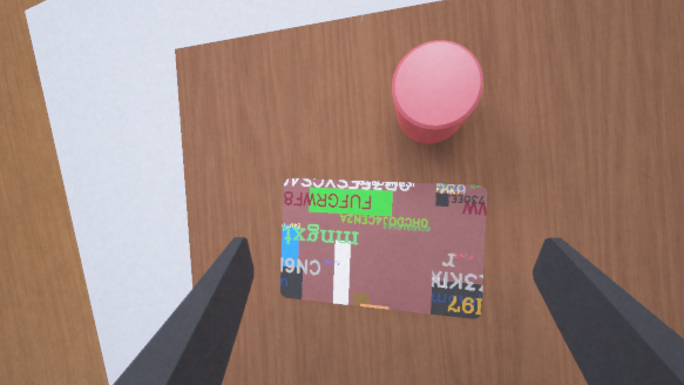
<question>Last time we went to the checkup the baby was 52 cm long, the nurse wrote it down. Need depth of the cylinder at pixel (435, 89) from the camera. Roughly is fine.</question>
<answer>It's about 10 cm away.</answer>
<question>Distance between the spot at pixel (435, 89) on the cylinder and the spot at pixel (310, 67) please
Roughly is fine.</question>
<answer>Looks like 7 cm.</answer>
